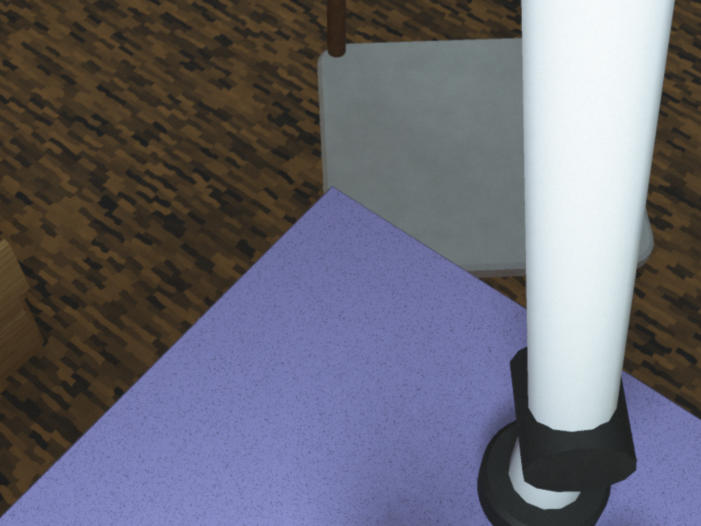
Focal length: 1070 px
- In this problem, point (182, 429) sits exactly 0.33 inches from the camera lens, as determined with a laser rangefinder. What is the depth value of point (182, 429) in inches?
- It looks closer to 32.2 inches, so I'd double-check that 0.33 inches.
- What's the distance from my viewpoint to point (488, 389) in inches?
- 33 inches
